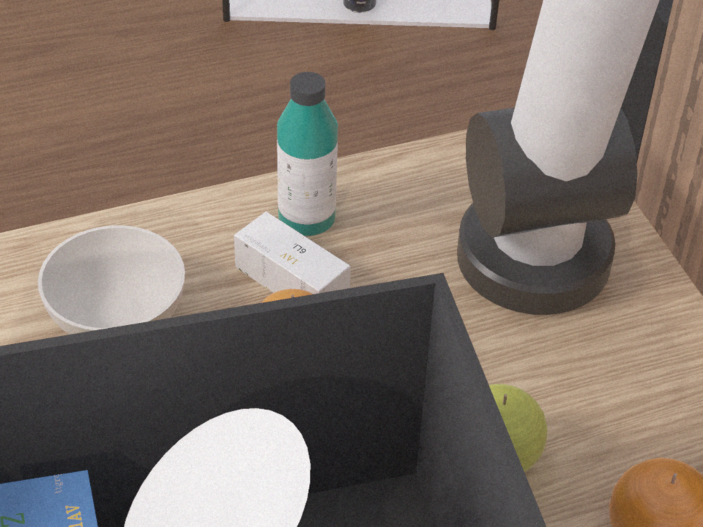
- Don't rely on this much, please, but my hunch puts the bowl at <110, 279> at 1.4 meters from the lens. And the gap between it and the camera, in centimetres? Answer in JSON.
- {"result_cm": 126.7}
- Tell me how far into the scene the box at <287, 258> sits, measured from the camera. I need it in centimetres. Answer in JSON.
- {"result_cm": 124.6}
